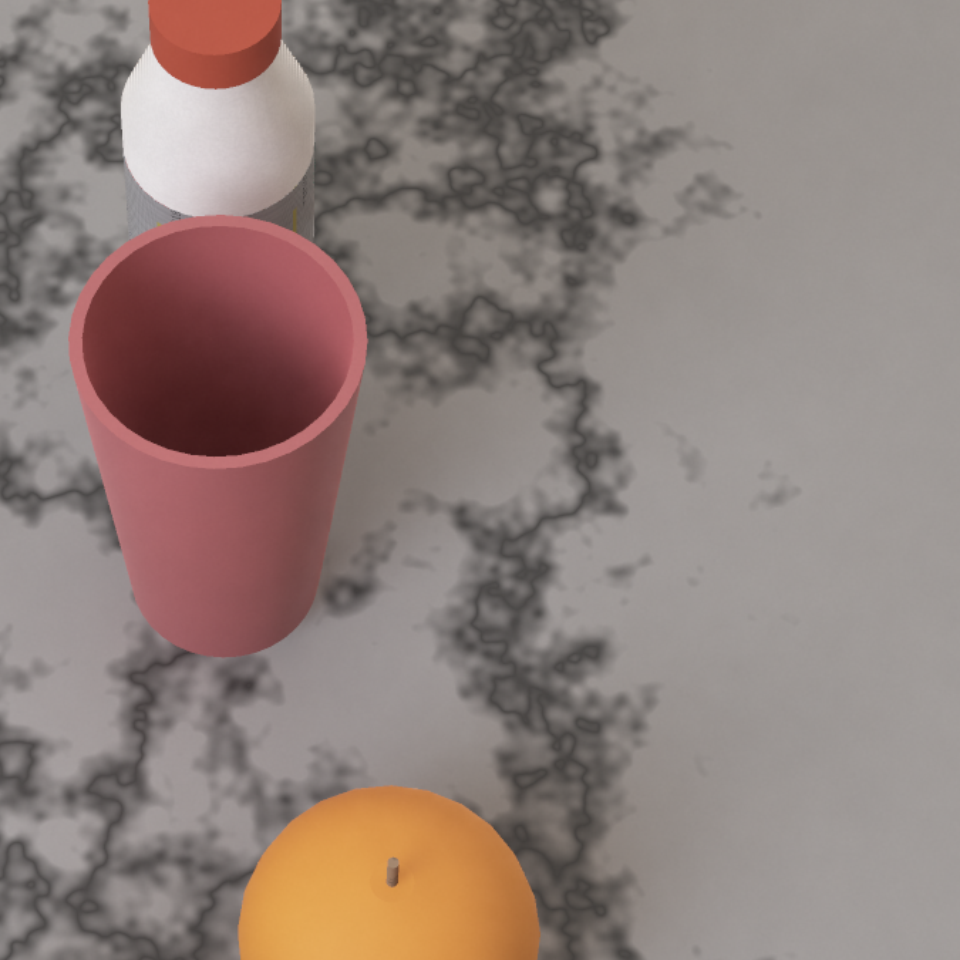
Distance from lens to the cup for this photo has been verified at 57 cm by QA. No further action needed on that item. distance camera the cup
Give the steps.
Distance ≈ 57.0 cm, as given
No estimate is needed, so the answer is 57.0 cm.
